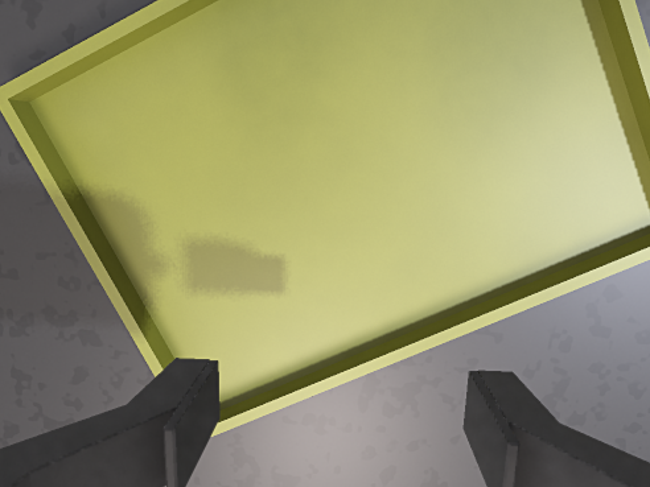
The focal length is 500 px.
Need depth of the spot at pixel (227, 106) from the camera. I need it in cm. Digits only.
23.3
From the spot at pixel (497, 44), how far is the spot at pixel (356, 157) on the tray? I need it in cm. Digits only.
7.8
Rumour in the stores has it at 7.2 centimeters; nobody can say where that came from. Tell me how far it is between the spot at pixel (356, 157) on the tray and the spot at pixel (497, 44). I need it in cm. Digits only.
7.8
